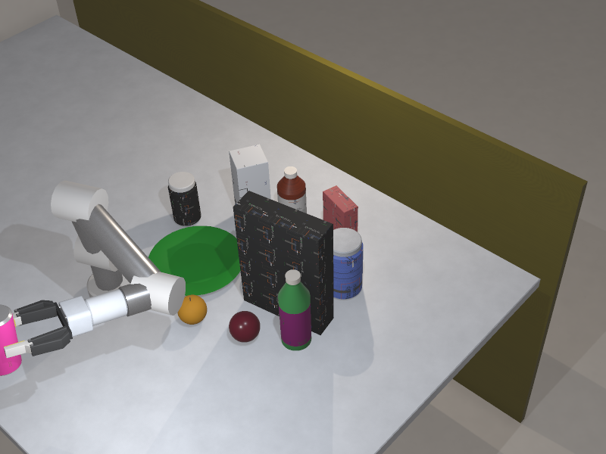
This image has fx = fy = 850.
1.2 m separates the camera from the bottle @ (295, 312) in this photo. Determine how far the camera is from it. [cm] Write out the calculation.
Distance from the camera = 120.0 cm (given)
No estimate is needed, so the answer is 120.0 cm.
